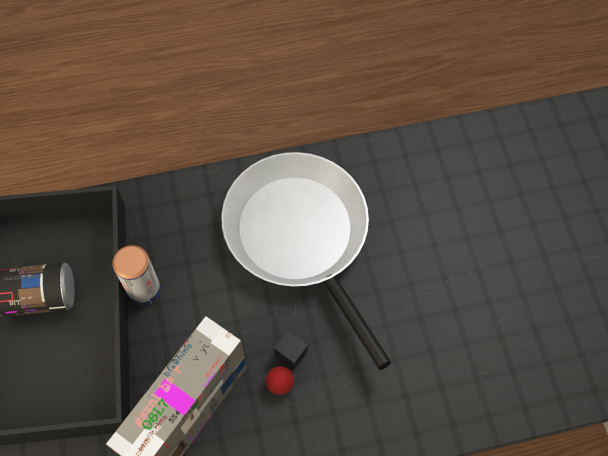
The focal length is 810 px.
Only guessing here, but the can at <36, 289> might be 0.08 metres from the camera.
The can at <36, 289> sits 1.23 metres from the camera.
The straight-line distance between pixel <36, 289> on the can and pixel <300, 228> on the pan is 0.43 metres.
